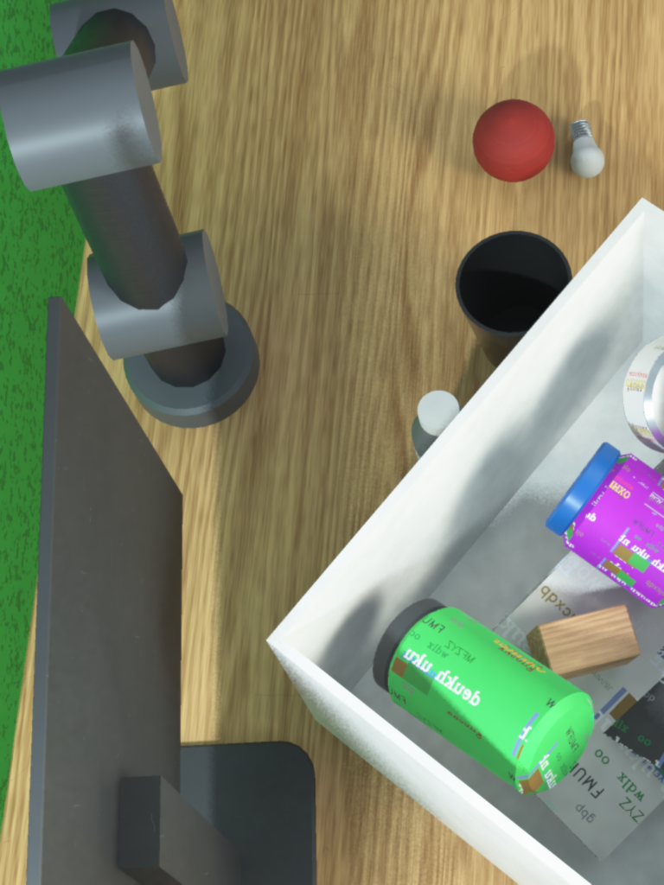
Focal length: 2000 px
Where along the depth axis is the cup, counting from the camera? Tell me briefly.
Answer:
Close to 5.2 feet.
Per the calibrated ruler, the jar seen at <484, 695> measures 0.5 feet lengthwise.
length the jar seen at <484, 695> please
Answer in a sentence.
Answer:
It's 0.5 feet long.
